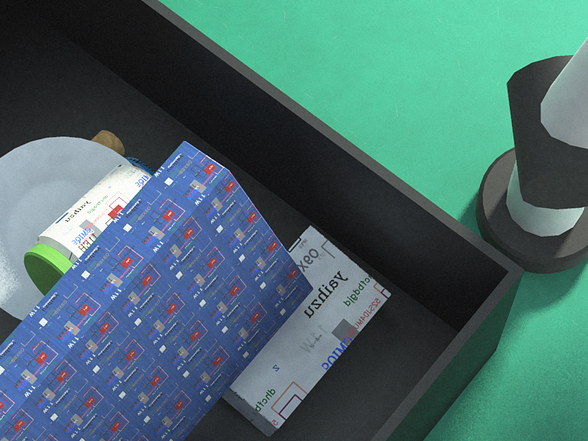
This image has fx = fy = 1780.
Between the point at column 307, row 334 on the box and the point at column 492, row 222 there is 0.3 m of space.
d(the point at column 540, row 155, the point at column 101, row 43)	0.7 m
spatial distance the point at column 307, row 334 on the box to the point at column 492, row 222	0.3 m
